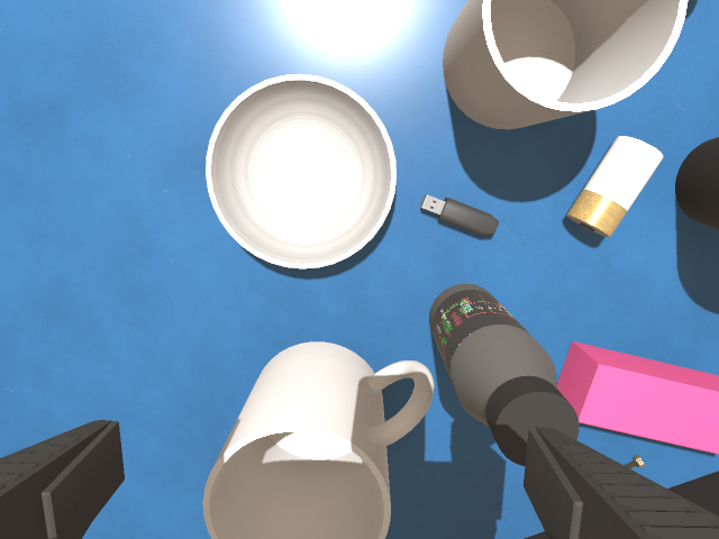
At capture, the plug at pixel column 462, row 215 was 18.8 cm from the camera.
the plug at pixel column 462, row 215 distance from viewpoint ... 18.8 cm
